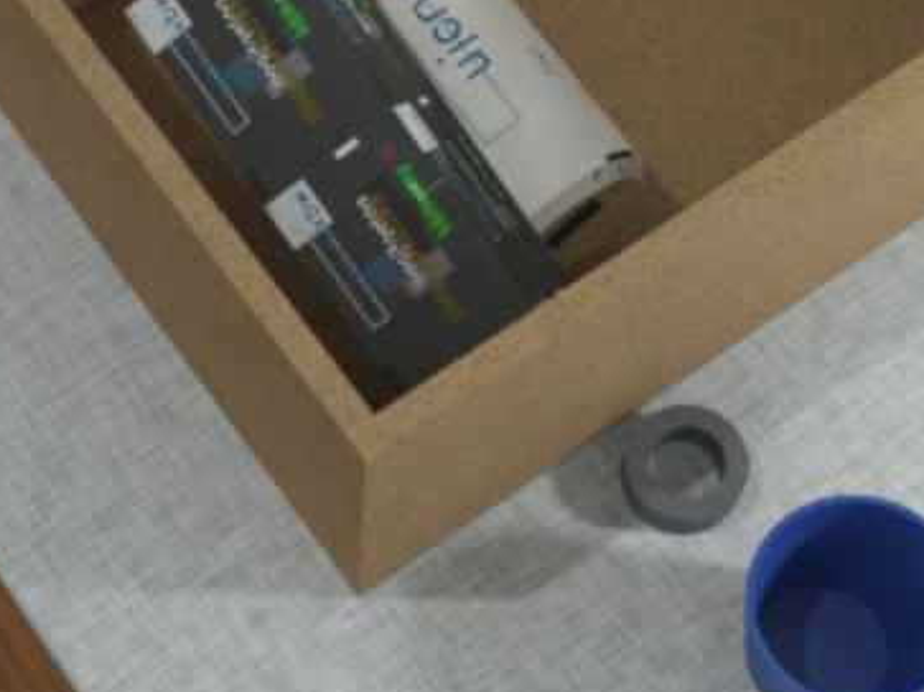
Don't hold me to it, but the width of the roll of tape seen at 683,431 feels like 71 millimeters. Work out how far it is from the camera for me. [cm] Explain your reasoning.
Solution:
Actual size ≈ 5.1 cm
Endpoints: (622, 469), (747, 469)
Size in the image = 747 − 622 = 125 px
Focal length ≈ 2380 px
Distance from the camera = focal length × actual size ÷ size in the image = 2380 × 5.1 ÷ 125 = 97.1 cm
